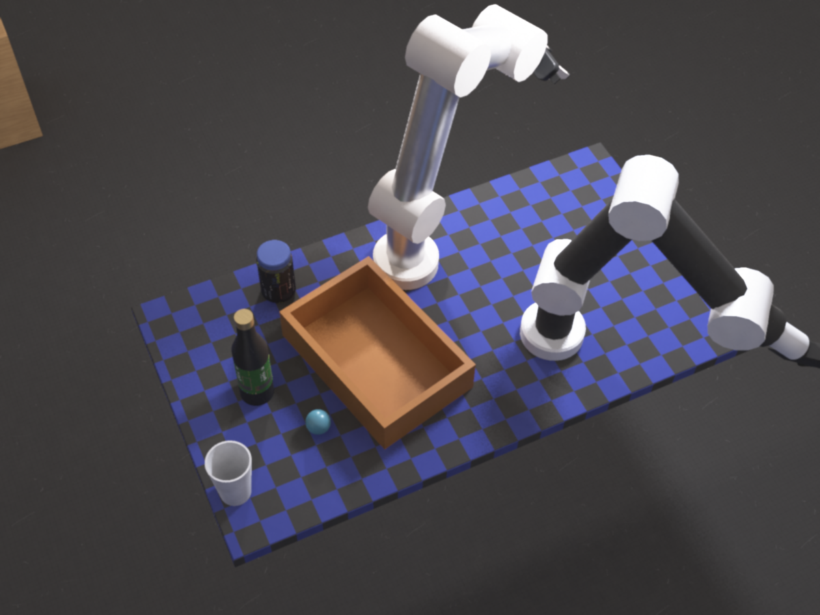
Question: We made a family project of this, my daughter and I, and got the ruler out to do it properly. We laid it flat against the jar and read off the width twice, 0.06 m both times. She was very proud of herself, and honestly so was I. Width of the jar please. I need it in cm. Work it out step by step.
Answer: Actual size ~ 6.0 cm (given)
So the width is 6.0 cm.
